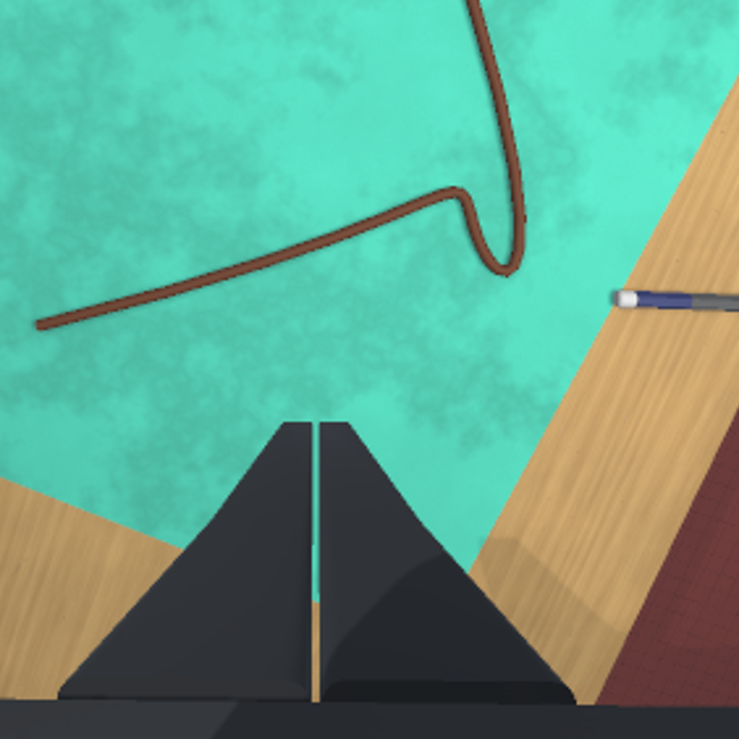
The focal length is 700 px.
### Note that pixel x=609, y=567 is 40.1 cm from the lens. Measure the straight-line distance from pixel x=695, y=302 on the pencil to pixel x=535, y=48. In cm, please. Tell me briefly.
It comes to 14.2 cm.

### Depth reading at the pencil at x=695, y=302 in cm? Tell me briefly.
Depth: 34.6 cm.

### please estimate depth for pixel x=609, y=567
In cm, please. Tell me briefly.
I'll go with the given 40.1 cm.

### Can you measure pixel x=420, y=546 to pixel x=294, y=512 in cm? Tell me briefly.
2 cm

